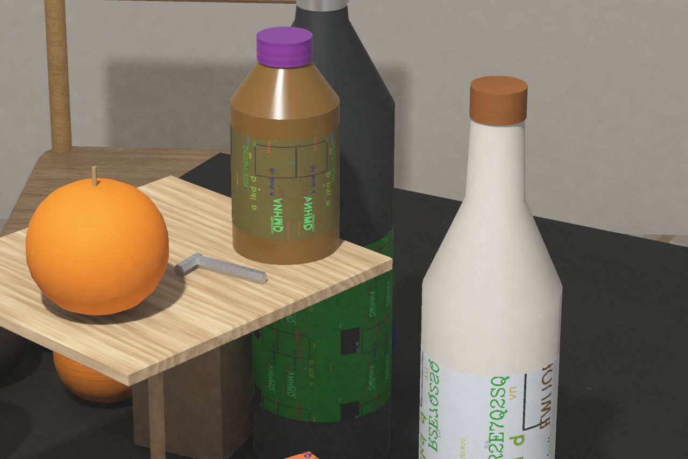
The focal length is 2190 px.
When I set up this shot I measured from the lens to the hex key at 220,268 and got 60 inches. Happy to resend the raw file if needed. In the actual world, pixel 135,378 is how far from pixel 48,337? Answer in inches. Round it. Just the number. 3
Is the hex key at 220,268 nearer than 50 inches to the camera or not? no
